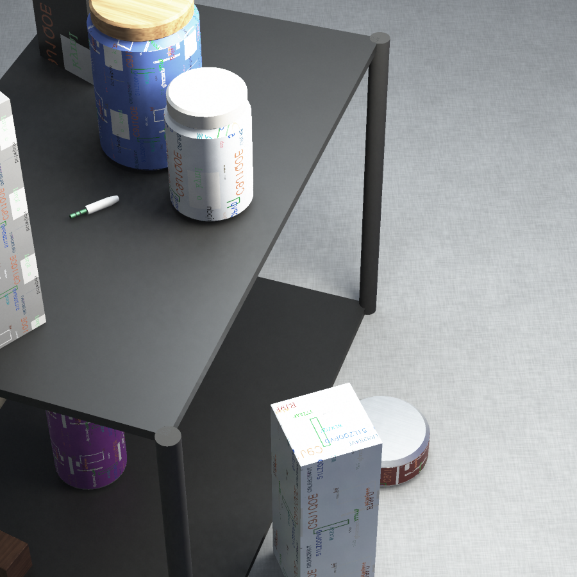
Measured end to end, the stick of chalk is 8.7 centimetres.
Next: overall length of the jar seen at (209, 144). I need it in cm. approx. 11 centimetres
